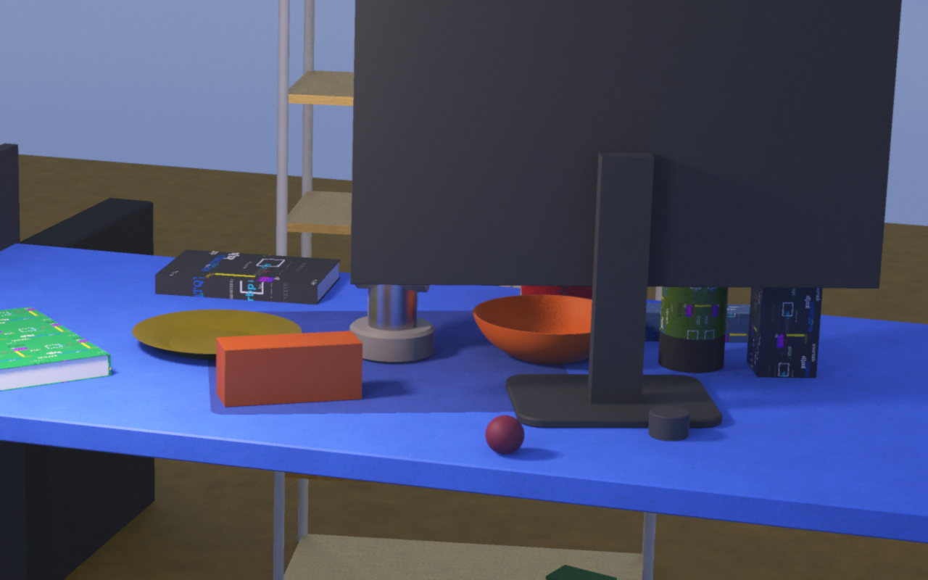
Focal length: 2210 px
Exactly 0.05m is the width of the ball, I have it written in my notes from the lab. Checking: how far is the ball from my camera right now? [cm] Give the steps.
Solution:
True span ≈ 5.0 cm (given)
Edges: (491, 420), (518, 448)
Span in the image = √((518 − 491)² + (448 − 420)²) = 39 px
Depth = focal length × true span / span in the image = 2210 × 5.0 / 39 = 283.3 cm
